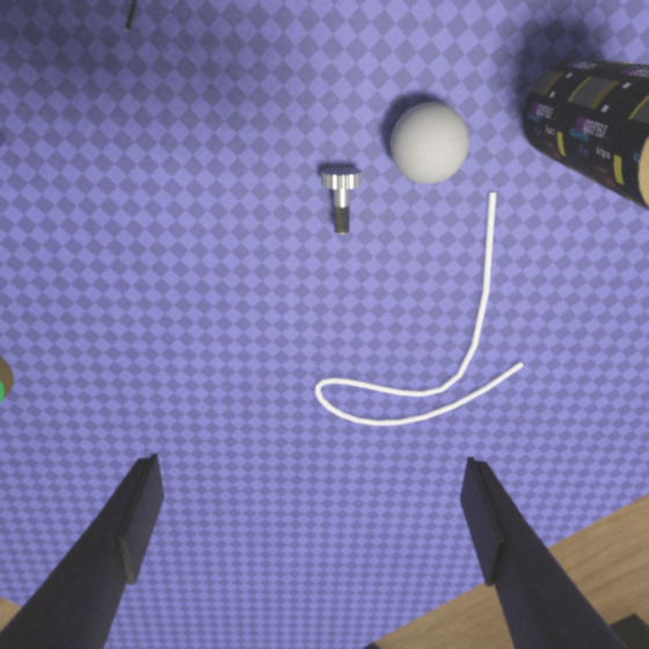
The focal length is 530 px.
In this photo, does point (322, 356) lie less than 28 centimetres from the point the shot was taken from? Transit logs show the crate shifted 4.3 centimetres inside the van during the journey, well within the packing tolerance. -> No
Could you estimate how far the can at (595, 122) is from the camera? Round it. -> 23 centimetres
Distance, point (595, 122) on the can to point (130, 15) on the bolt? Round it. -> 24 centimetres
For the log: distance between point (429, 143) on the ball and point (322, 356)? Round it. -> 17 centimetres
